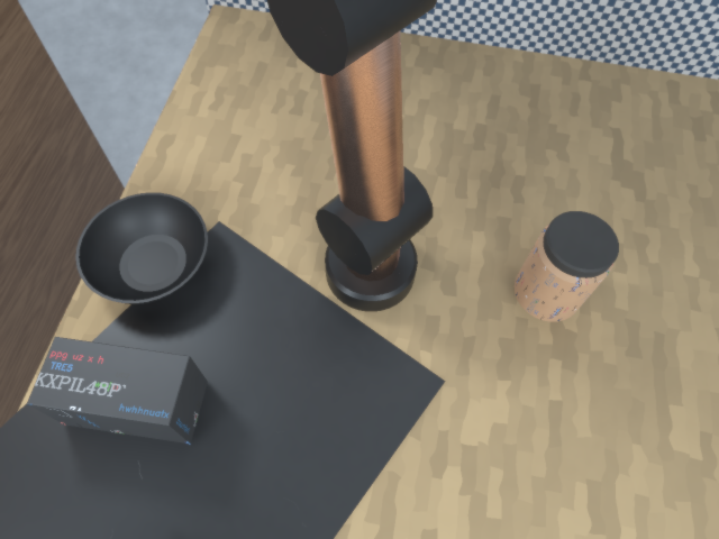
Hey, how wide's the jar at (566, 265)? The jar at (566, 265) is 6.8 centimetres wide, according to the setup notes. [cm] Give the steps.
Real span = 6.8 cm (your figure)
Answer: 6.8 cm
